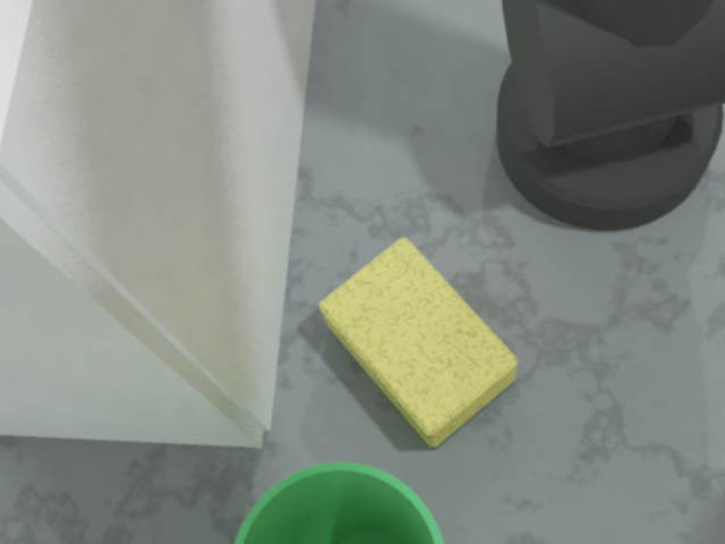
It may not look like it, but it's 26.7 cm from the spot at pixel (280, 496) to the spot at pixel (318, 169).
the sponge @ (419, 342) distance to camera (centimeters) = 55.2
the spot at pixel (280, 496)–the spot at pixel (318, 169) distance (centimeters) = 26.7
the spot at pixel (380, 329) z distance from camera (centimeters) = 55.7
